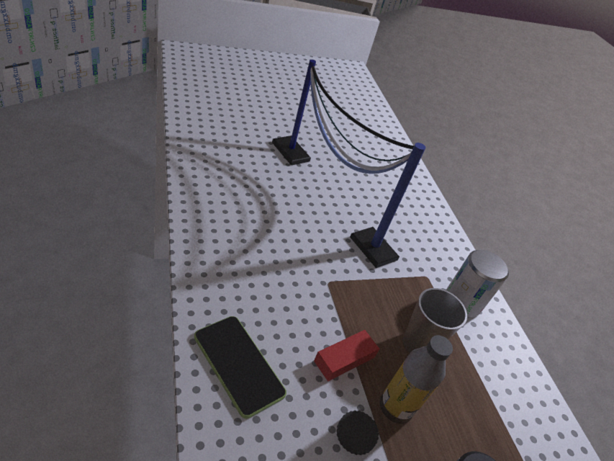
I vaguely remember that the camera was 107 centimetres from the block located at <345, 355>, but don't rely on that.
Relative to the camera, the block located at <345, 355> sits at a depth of 77 centimetres.
